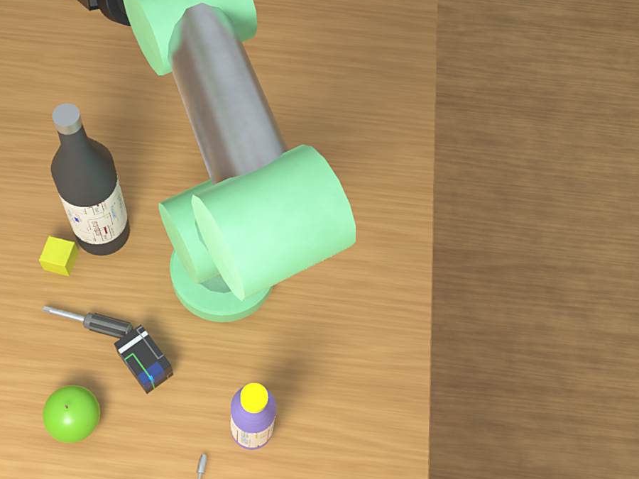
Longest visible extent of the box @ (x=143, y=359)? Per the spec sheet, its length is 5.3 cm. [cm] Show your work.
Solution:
Physical size = 5.3 cm (as stated)
There's nothing to calculate: the length is 5.3 cm.
